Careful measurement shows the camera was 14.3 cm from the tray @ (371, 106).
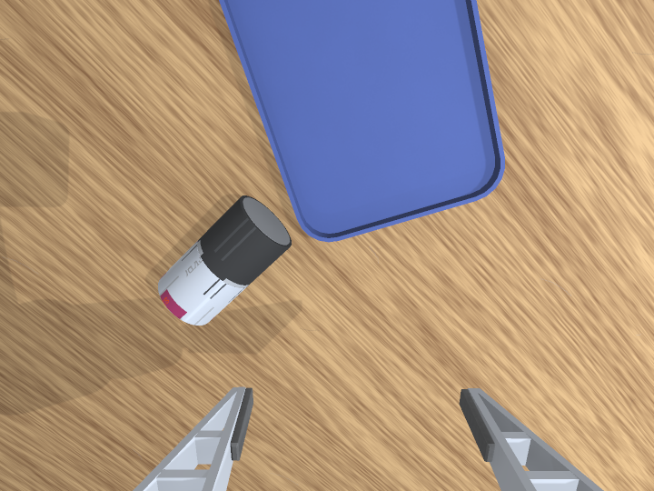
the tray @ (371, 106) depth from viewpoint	14.3 cm
